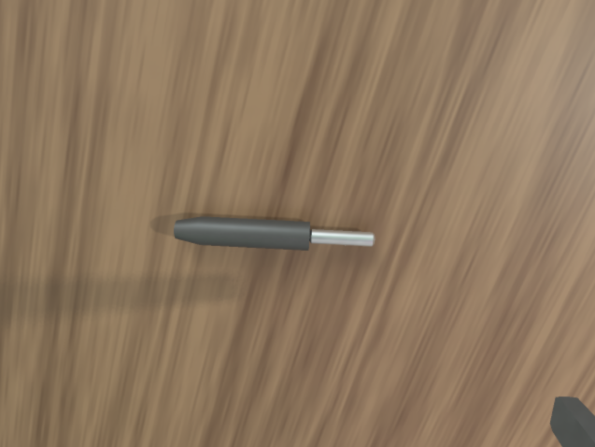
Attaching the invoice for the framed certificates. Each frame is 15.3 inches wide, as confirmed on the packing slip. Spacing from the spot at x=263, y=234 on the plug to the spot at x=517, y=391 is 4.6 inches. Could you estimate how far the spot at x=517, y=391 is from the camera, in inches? 7
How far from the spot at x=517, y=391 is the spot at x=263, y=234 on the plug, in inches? 4.6
